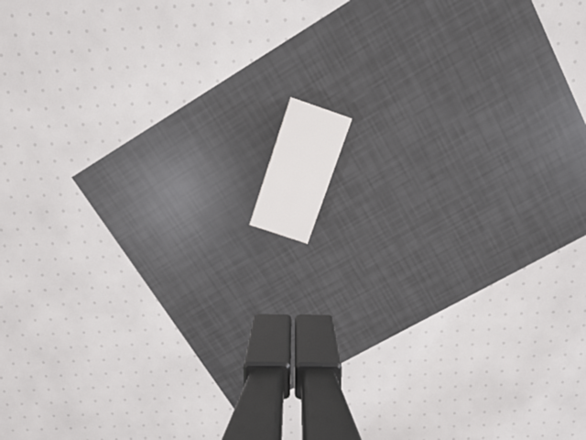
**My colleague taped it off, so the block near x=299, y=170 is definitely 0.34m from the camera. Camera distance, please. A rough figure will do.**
0.34m

